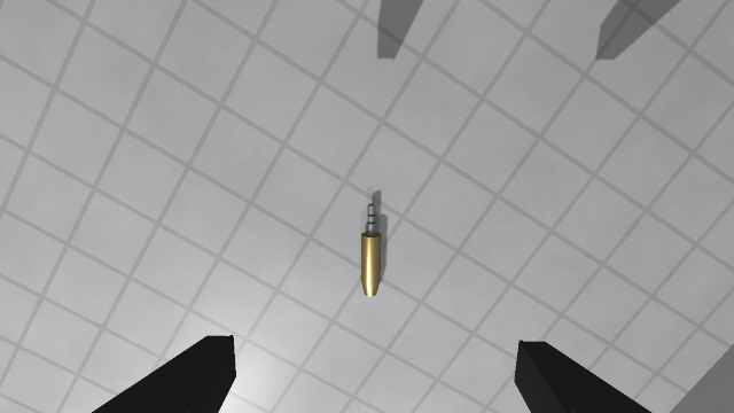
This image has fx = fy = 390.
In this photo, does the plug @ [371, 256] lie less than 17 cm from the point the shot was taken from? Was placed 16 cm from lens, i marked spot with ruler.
yep
